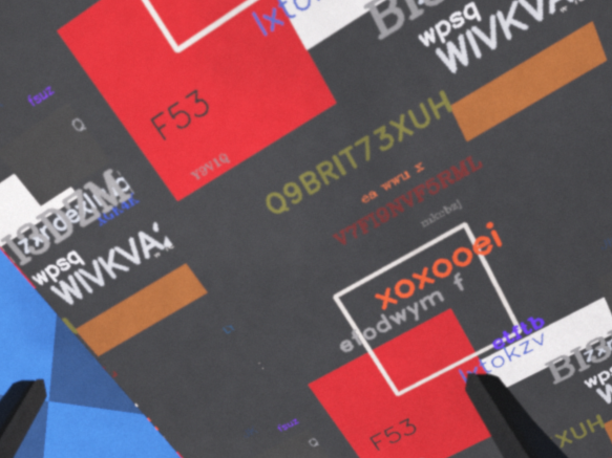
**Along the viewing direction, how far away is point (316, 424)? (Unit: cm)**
12.9

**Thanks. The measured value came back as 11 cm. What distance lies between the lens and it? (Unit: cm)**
11

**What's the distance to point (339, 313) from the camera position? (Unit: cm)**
10.1

